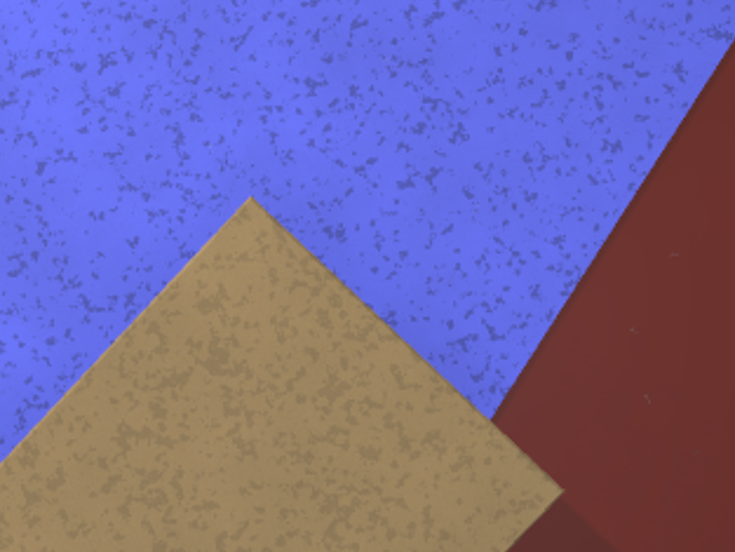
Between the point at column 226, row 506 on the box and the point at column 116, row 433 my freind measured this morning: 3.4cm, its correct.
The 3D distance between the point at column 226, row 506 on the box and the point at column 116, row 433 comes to 3.4cm.
